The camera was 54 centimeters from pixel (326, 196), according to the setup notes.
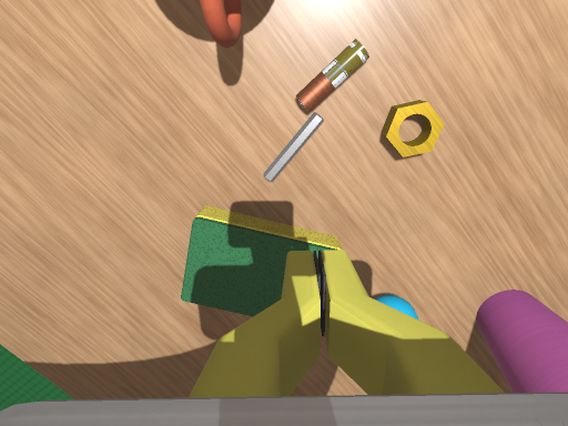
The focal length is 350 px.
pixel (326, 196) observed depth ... 54 centimeters
